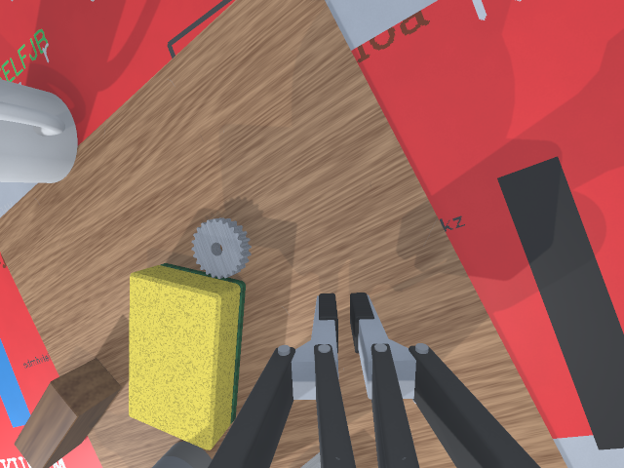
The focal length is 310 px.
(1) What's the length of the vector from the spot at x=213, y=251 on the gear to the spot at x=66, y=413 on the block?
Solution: 17.7 centimetres.
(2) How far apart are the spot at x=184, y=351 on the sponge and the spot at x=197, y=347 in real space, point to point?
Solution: 1.1 centimetres.
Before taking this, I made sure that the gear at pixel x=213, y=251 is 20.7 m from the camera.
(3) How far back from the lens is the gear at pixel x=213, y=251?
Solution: 20.7 m can't be right. It looks like about 20.7 centimetres.
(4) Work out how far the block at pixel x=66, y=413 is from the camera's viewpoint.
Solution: 23.5 centimetres.
